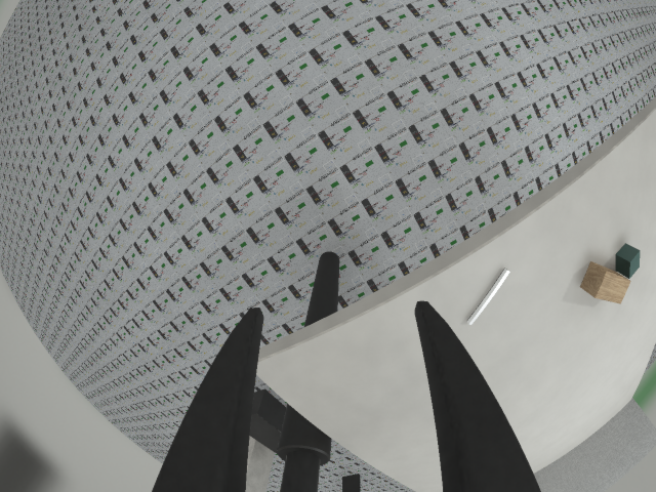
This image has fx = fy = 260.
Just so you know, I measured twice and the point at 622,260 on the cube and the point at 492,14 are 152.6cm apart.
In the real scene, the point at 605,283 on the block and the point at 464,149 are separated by 110.6cm, point to point.
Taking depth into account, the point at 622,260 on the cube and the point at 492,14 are 152.6cm apart.
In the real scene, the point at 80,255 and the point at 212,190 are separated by 152.2cm, point to point.
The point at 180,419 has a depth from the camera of 211.2cm.
